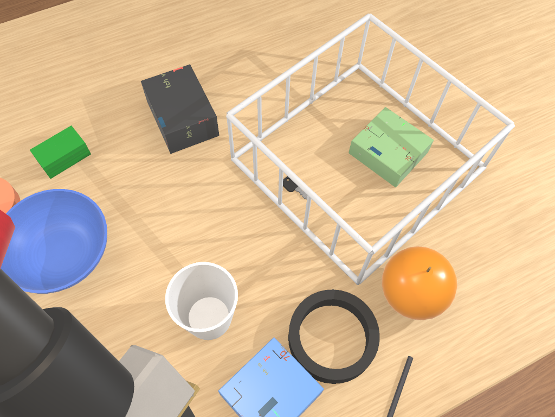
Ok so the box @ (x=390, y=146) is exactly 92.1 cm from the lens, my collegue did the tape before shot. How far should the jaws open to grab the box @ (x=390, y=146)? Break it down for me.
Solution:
Depth ≈ 92.1 cm (given)
Endpoints: (364, 127), (416, 164)
Apparent size = √((416 - 364)² + (164 - 127)²) = 64 px
Focal length ≈ 550 px
True size = depth · apparent size / focal length = 92.1 · 64 / 550 = 10.7 cm
